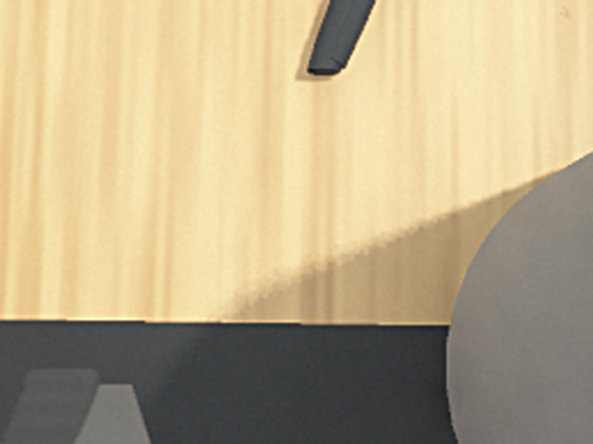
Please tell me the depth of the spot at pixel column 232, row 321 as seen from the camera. approx. 223 millimetres
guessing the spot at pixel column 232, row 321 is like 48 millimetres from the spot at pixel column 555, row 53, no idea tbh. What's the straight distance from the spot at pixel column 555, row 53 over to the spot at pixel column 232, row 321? approx. 86 millimetres
